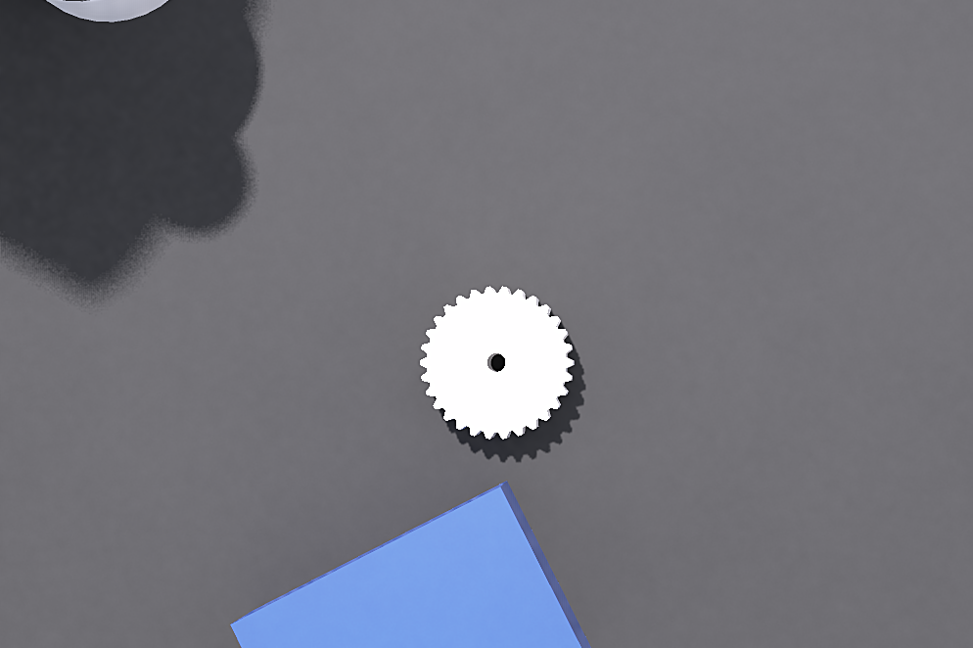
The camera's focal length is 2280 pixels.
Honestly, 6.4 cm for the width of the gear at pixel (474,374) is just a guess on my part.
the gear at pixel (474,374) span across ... 4.6 cm.
